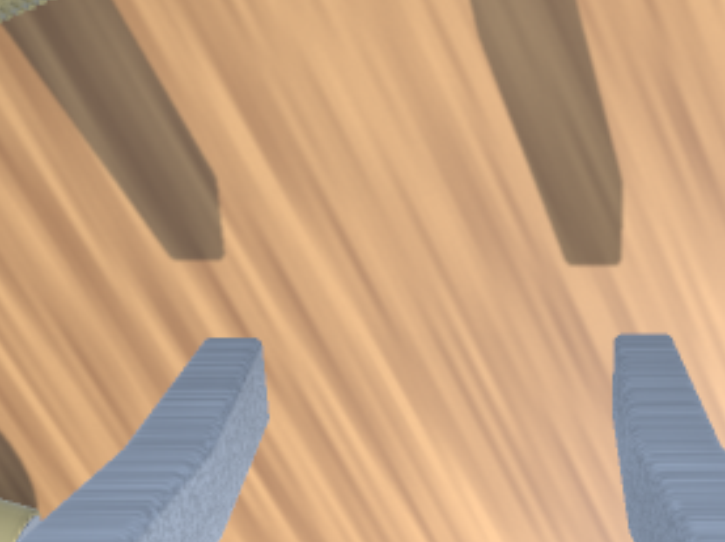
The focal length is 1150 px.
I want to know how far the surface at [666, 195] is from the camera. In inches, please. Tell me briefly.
5.2 in from the camera.
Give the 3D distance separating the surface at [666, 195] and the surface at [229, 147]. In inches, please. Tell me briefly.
Looks like 2 in.
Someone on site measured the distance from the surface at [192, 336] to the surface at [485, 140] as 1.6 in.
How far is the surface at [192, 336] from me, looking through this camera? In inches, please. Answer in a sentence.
That's 5.3 in.
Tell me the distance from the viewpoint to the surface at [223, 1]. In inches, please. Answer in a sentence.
The depth is 4.6 in.
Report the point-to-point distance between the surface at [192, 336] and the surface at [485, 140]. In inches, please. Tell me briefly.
1.6 in
